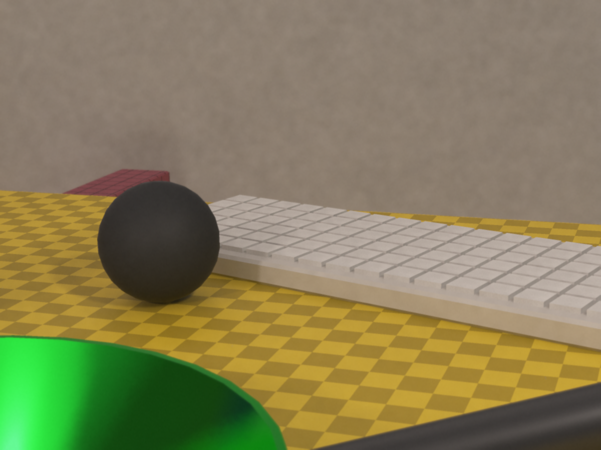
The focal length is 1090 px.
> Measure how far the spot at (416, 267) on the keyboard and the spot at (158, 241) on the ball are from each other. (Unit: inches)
Close to 5.6 inches.
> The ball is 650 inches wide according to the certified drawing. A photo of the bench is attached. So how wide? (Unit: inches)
650 inches can't be right. It looks like about 2.6 inches.
